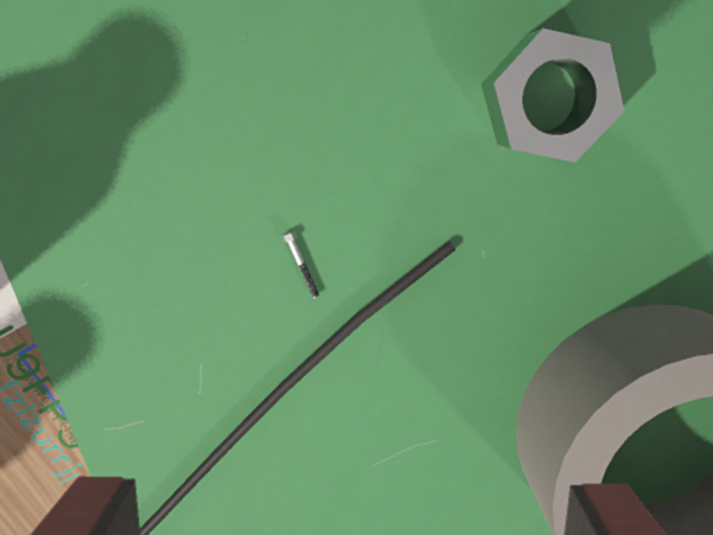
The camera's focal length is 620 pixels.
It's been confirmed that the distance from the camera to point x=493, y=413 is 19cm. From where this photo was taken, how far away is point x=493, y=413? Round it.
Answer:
That's given as 19cm.
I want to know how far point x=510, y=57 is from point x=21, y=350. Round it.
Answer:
It comes to 16cm.
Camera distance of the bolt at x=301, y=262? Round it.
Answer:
17cm from the camera.
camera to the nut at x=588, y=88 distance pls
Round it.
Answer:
16cm.
